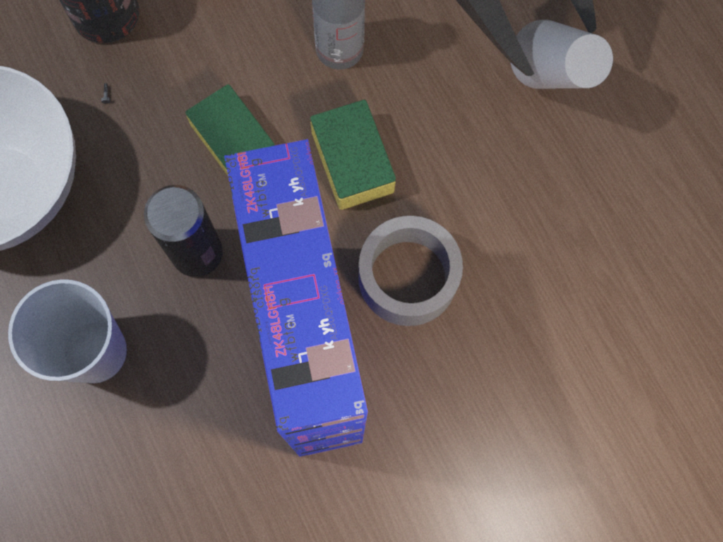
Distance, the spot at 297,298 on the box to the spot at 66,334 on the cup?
~36.3 centimetres
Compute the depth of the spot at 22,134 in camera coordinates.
~96 centimetres
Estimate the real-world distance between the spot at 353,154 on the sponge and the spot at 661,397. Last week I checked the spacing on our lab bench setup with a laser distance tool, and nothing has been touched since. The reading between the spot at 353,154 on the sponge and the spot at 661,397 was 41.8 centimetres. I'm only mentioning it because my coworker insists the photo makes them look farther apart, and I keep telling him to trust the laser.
41.8 centimetres
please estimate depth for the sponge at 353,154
~99.2 centimetres
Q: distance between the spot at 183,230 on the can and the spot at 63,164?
~22.6 centimetres
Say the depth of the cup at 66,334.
~96.7 centimetres
